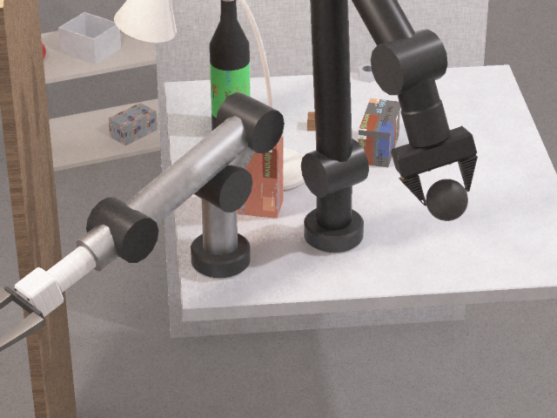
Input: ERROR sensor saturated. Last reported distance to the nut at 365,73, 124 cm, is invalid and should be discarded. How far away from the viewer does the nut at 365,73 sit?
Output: 338 cm
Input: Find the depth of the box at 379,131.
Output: 309 cm
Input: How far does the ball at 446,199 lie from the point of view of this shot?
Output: 258 cm
